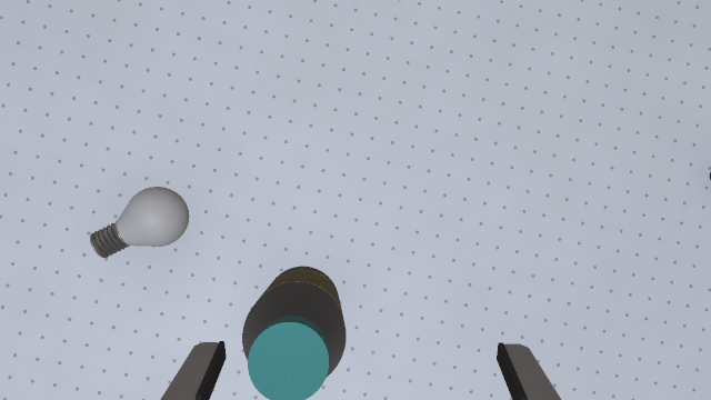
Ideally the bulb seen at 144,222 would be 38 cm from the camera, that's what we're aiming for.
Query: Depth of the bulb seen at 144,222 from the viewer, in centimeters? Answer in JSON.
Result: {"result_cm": 28.3}
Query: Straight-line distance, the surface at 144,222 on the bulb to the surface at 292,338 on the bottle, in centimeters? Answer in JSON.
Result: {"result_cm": 14}
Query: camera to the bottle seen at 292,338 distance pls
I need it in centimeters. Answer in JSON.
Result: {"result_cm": 18.7}
